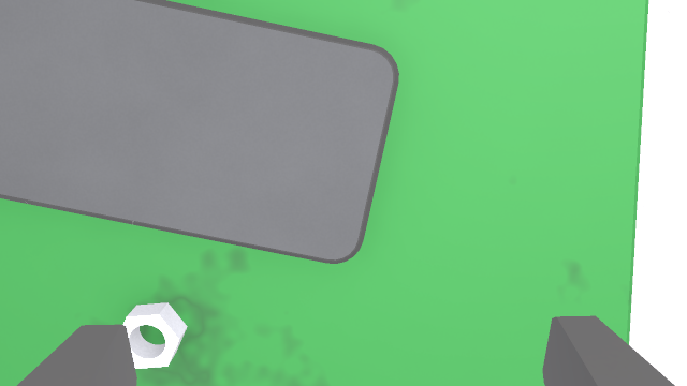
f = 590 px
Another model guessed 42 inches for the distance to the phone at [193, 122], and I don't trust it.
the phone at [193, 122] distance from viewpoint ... 7.3 inches
